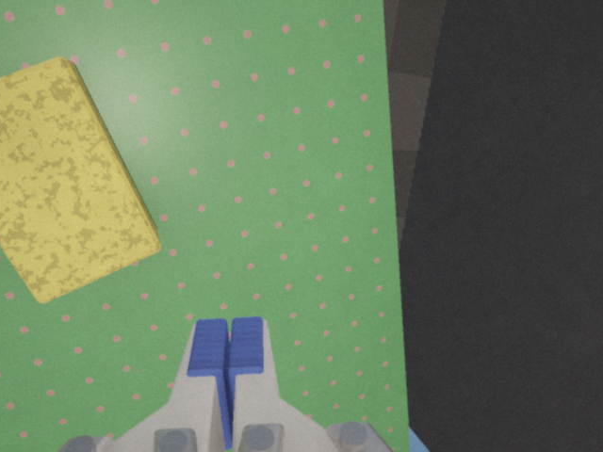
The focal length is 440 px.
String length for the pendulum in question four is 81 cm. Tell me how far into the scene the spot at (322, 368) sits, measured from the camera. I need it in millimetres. Around 325 millimeters.
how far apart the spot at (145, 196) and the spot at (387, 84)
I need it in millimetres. Around 163 millimeters.
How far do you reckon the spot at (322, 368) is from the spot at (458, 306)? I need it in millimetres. Around 414 millimeters.
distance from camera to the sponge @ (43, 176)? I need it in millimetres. Around 190 millimeters.
